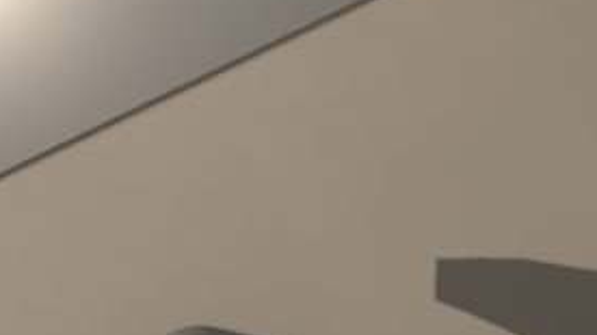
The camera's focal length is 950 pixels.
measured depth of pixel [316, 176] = 233 mm.
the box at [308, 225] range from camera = 236 mm.
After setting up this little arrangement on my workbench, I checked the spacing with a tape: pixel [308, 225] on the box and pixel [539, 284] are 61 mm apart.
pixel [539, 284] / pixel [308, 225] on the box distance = 61 mm.
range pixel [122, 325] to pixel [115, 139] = 48 mm.
